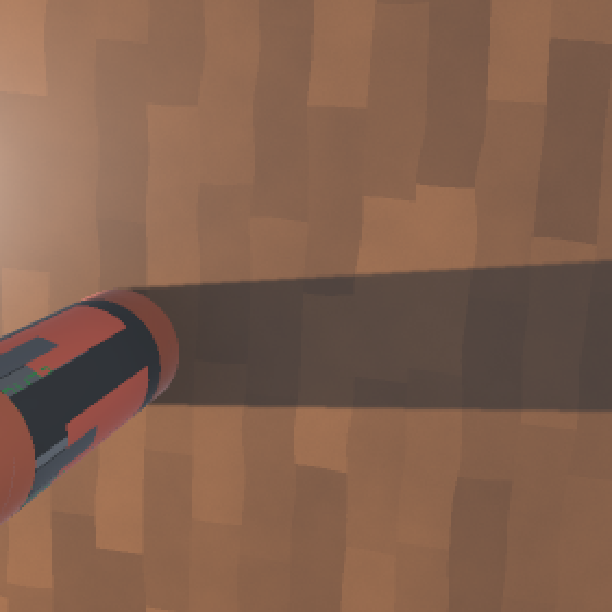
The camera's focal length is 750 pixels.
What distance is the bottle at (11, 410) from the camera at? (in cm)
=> The distance between the lens and the bottle at (11, 410) is 21.8 centimetres.
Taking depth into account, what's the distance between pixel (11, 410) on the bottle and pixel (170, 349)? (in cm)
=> Pixel (11, 410) on the bottle and pixel (170, 349) are 8.3 centimetres apart.
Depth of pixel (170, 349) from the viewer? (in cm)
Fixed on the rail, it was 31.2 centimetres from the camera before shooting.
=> In camera coordinates, pixel (170, 349) has a depth of 31.2 centimetres.
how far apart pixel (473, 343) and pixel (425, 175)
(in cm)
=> Measured in 3D, the distance from pixel (473, 343) to pixel (425, 175) is 6.6 centimetres.
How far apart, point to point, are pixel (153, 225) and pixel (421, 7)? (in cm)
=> Taking depth into account, pixel (153, 225) and pixel (421, 7) are 13.6 centimetres apart.
